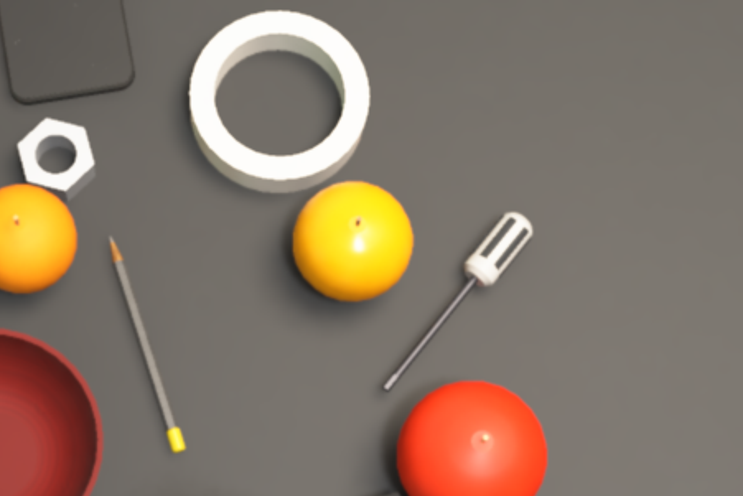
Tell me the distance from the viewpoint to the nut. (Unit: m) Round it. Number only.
1

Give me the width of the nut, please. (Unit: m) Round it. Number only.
0.04

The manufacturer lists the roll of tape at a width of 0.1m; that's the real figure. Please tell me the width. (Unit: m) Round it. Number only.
0.1

